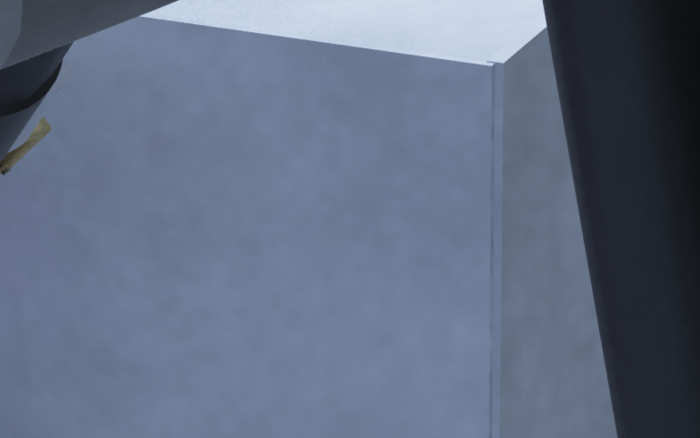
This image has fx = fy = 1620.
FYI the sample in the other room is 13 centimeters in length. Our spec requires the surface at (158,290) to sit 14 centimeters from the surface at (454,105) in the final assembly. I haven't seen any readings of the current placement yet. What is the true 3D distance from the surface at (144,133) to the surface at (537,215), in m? Around 0.177 m, point to point.
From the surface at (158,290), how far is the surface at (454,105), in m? About 0.188 m apart.
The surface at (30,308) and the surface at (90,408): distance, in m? I get 0.057 m.
